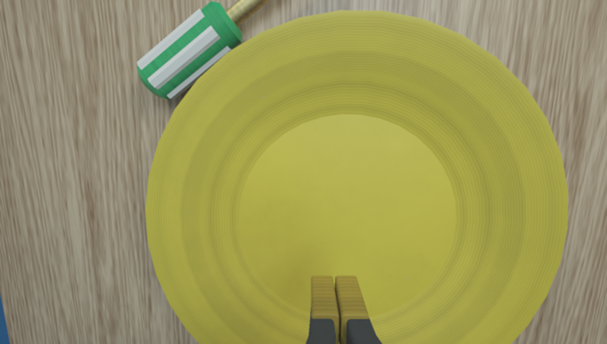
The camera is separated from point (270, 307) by 19.7 cm.
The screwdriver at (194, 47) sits 14.9 cm from the camera.
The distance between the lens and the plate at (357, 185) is 18.1 cm.
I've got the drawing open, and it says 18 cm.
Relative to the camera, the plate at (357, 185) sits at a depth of 18 cm.
